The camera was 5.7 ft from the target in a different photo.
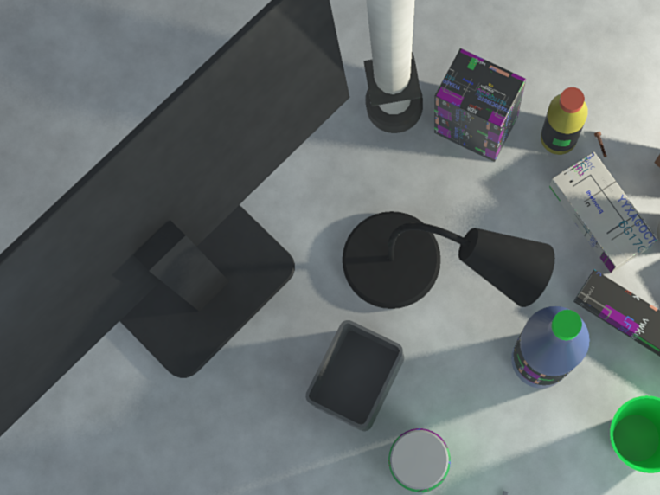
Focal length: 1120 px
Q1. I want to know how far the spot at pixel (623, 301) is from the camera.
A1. The scene depth at the spot at pixel (623, 301) is 4.6 ft.

